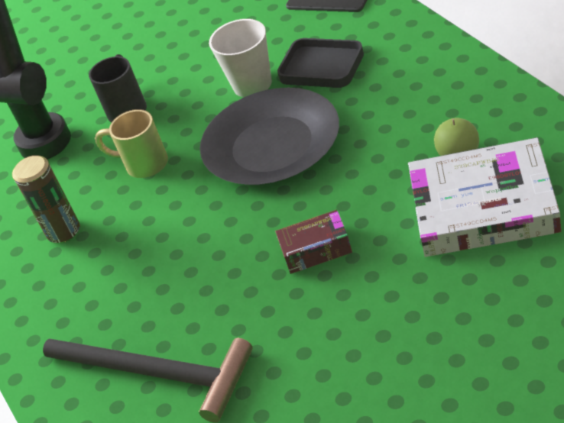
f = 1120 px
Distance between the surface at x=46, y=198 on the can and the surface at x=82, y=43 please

Roughly 1.7 ft.

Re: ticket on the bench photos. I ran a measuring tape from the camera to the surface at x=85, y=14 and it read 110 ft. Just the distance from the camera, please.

It looks closer to 6.8 ft, so I'd double-check that 110 ft.

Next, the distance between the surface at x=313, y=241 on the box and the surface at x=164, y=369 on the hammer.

Roughly 0.8 ft.

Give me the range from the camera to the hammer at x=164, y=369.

Roughly 4.6 ft.

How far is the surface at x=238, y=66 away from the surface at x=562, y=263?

Roughly 2 ft.

